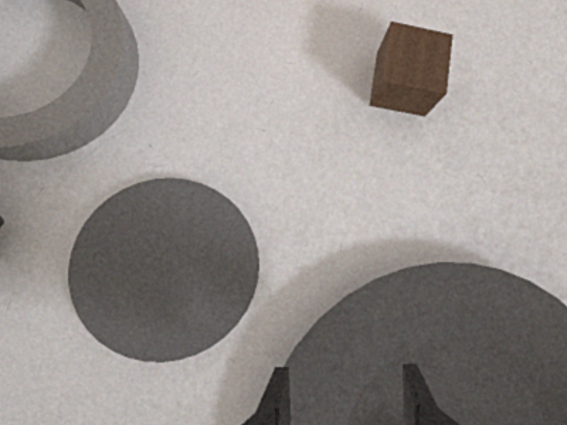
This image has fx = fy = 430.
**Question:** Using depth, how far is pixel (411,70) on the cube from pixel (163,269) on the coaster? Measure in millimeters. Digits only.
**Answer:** 154

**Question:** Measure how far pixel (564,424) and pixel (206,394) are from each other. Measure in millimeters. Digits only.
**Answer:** 179

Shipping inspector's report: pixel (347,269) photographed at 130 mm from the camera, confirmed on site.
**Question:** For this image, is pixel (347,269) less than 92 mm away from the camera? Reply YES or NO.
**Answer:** NO.

